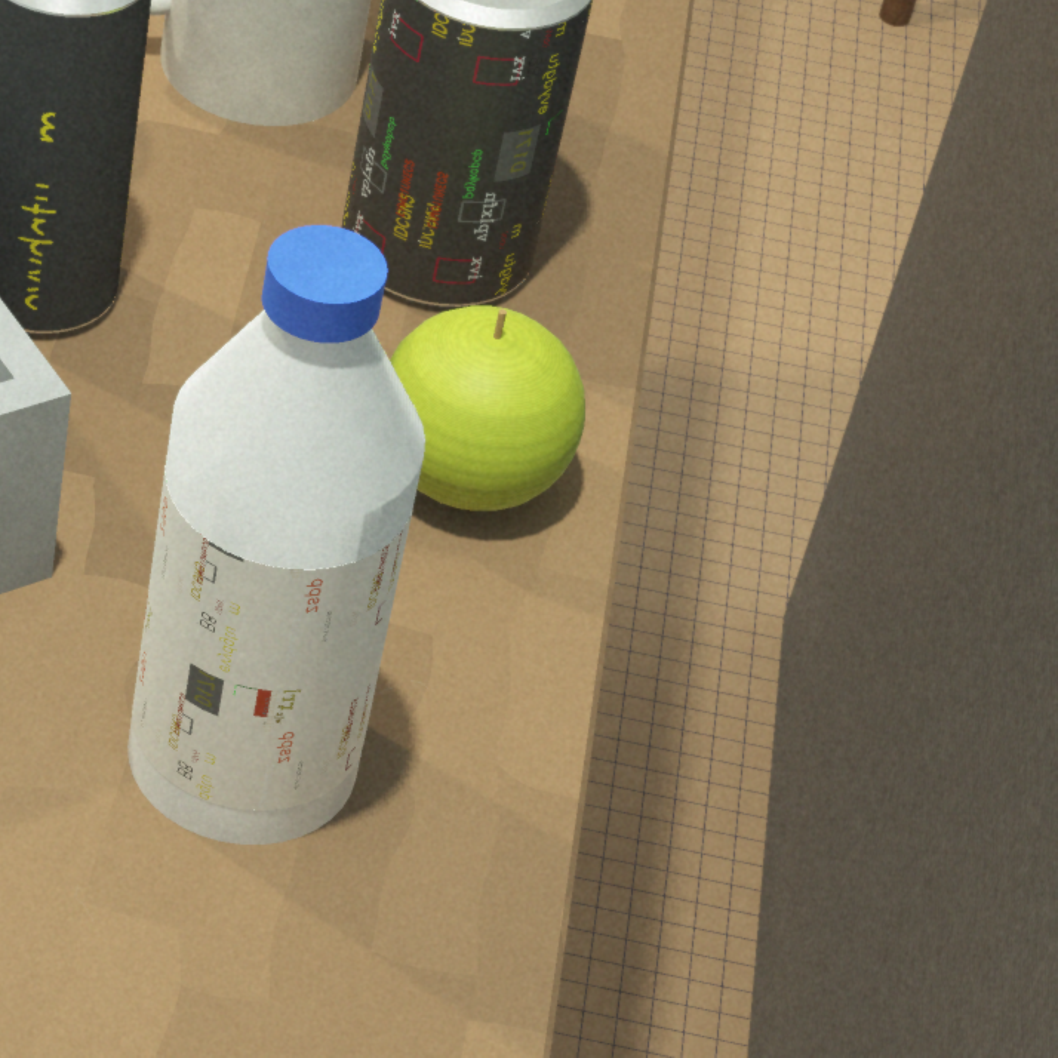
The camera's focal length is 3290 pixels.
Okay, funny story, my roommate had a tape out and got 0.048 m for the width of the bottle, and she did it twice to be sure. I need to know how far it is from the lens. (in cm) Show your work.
Real span = 4.8 cm, as given
Edges: (159, 517), (403, 552)
Apparent span = sqrt((403 - 159)^2 + (552 - 517)^2) = 246 px
Depth = focal length * real span / apparent span = 3290 * 4.8 / 246 = 64.2 cm
